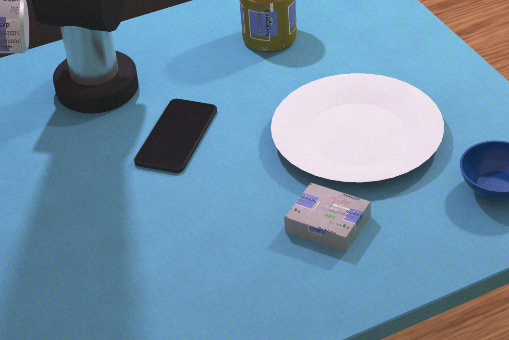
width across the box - 9 cm
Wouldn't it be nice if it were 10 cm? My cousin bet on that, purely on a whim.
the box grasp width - 9 cm
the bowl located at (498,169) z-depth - 159 cm
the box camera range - 149 cm
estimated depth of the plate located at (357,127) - 166 cm
